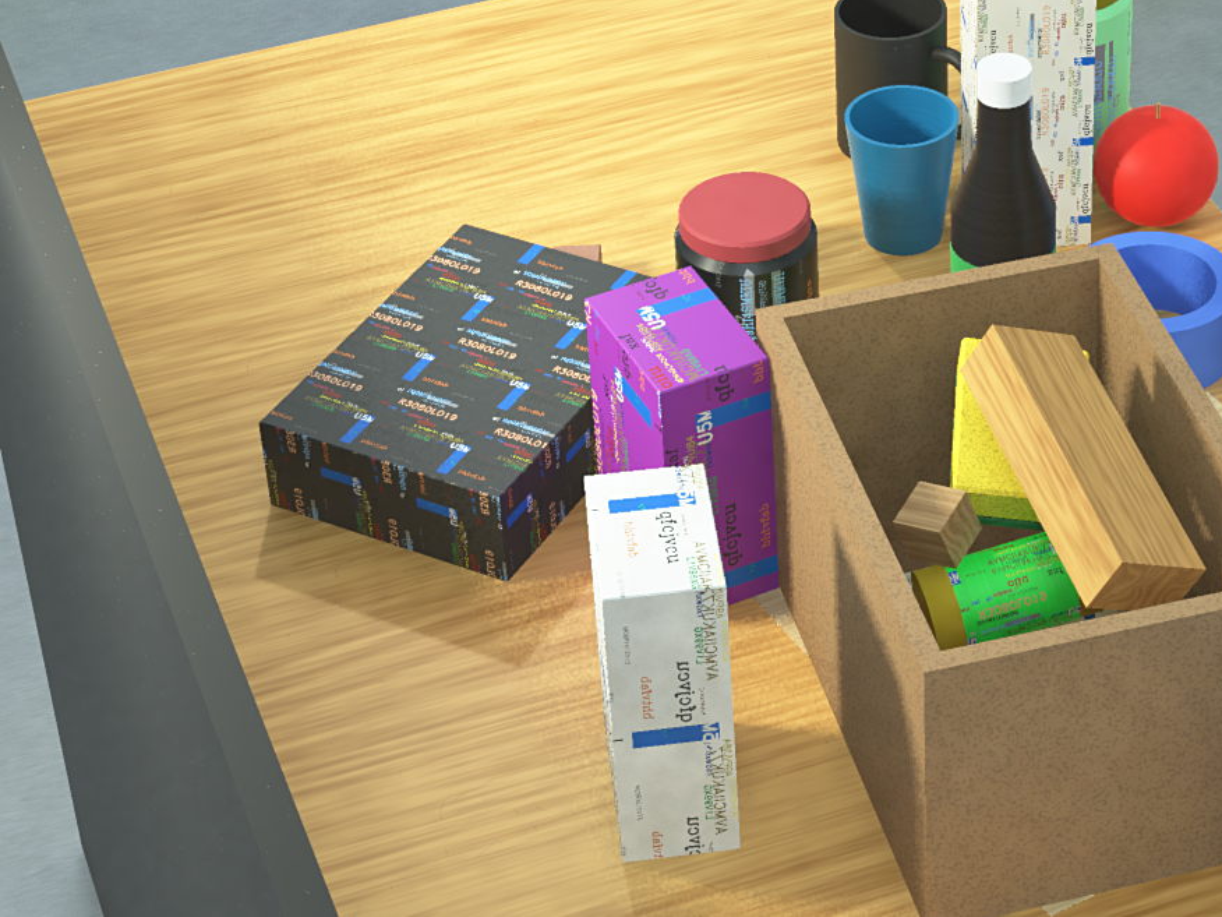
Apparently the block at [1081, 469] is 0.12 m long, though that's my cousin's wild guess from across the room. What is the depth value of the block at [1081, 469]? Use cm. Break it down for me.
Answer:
Actual size ≈ 16.7 cm
Opposite edges: (998, 325), (1155, 605)
Size in pixels = sqrt((1155 - 998)^2 + (605 - 325)^2) = 321 px
Focal length ≈ 3520 px
Distance = focal length * actual size / size in pixels = 3520 * 16.7 / 321 = 183.1 cm
